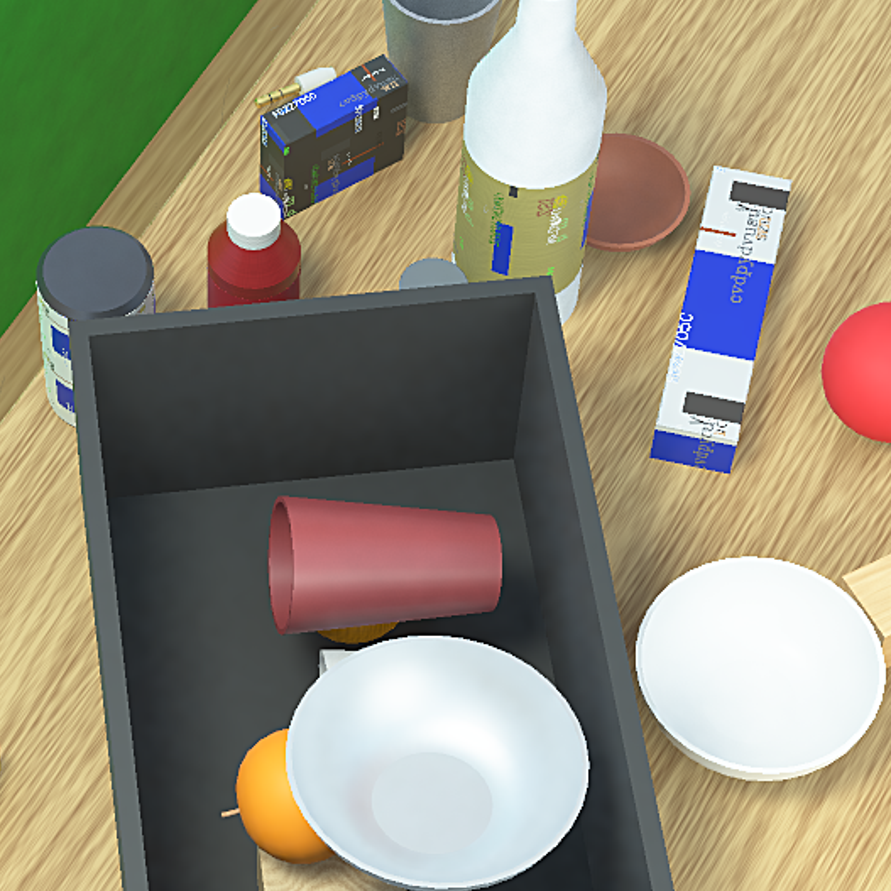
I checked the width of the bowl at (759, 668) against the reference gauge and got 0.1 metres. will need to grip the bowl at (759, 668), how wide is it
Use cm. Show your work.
True size ~ 10.0 cm (as stated)
No estimate is needed, so the answer is 10.0 cm.
